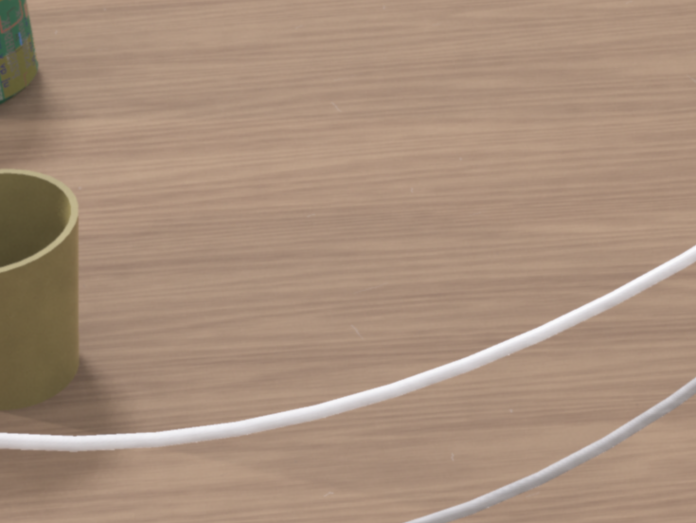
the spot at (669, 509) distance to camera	63.8 cm
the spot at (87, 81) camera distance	92.6 cm
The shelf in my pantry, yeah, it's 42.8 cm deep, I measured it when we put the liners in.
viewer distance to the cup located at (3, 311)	66.7 cm
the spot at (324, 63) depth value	92.8 cm
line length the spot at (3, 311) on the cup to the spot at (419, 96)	30.5 cm
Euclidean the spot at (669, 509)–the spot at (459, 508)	20.3 cm
